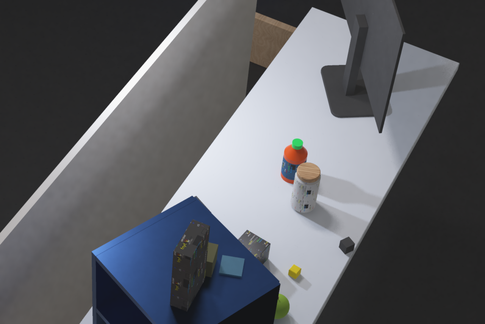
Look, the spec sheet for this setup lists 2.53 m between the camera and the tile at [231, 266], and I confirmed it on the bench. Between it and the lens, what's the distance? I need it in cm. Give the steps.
Distance from the camera: about 253.0 cm (as stated)
No estimate is needed, so the answer is 253.0 cm.
